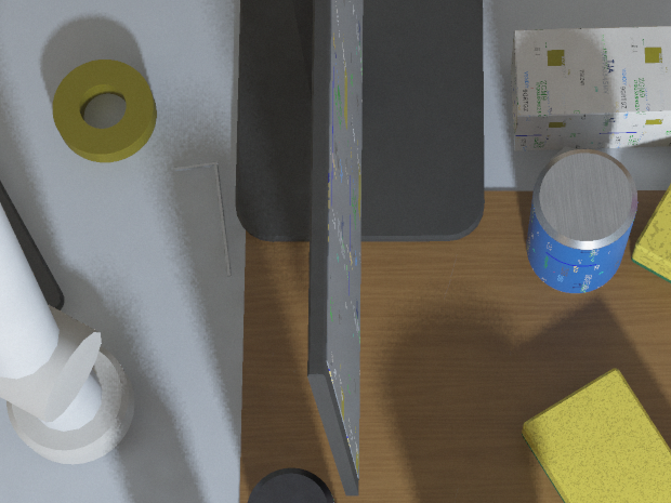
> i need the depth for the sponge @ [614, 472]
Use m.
1.34 meters
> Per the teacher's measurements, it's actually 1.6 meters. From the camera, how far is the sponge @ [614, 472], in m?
1.6 meters
